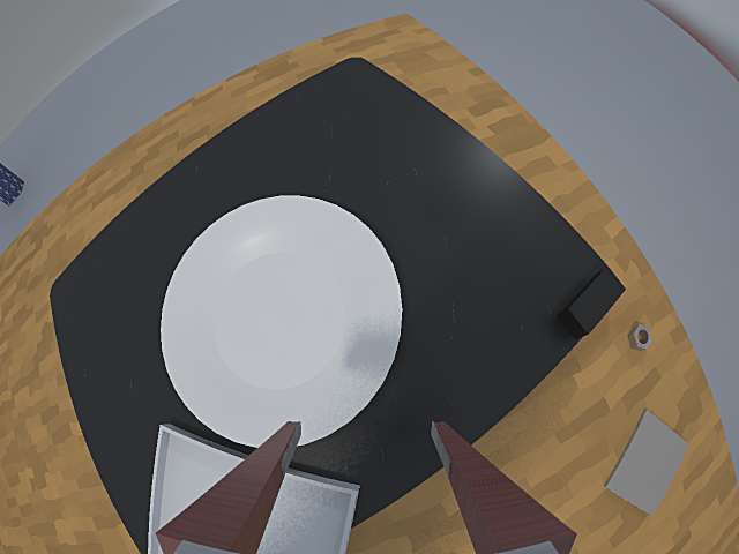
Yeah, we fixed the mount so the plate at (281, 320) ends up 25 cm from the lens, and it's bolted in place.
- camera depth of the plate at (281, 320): 25 cm
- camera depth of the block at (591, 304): 21 cm
